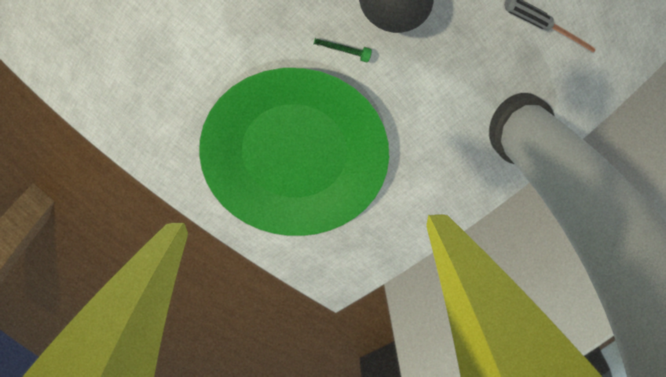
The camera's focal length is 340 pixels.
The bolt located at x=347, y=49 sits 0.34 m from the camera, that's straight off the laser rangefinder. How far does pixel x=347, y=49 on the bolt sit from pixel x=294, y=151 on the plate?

0.139 m.

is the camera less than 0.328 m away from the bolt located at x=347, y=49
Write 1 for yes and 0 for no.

0

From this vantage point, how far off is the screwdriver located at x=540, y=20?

0.309 m.

